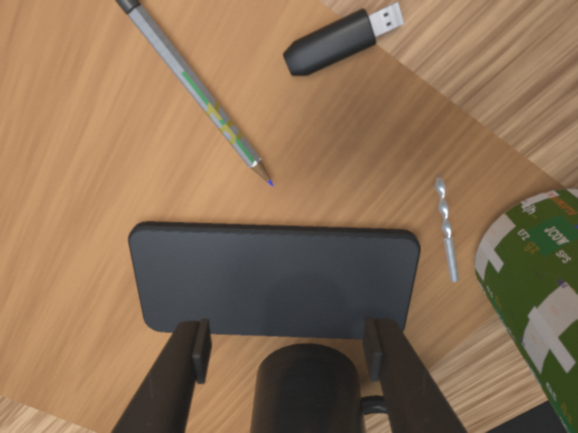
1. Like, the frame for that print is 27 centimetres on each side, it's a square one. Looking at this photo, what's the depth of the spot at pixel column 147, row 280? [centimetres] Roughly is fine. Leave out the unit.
23
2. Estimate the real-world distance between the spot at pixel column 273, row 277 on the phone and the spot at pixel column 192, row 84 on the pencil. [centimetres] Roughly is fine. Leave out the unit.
10
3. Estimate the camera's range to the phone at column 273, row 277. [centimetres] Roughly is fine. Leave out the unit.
22
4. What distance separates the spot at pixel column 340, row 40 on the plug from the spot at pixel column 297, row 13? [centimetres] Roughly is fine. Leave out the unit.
2
